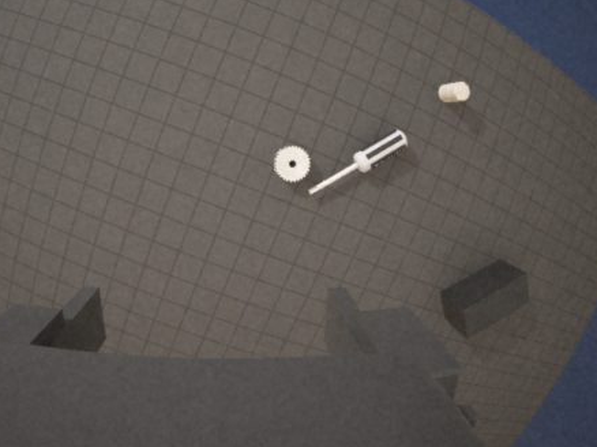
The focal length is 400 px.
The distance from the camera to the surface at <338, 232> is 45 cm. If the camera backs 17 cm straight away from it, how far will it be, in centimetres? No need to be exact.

62 cm

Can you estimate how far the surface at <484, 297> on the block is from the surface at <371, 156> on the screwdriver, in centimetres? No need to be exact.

22 cm

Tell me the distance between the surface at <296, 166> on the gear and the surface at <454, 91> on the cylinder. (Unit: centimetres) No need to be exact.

19 cm

